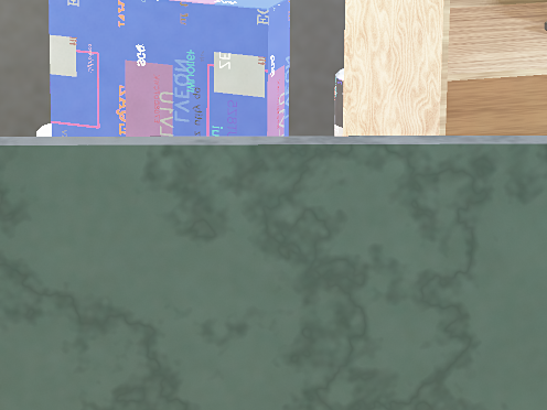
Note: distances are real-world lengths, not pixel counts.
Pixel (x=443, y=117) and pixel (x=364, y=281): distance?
0.63 metres

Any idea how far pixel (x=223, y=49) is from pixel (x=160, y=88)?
0.07 metres

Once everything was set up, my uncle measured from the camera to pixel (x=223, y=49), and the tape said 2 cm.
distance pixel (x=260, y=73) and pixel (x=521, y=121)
0.47 metres

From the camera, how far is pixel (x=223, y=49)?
It looks closer to 2.02 metres, so I'd double-check that 2 cm.

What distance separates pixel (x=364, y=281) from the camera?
1.47 metres

